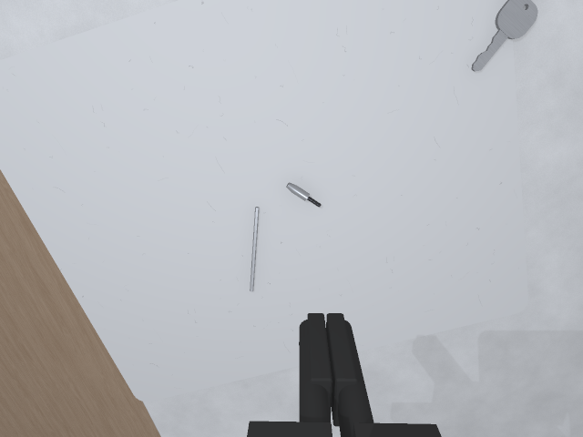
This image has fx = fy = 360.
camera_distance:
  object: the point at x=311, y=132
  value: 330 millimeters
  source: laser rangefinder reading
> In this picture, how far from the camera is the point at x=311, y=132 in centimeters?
33 centimetres
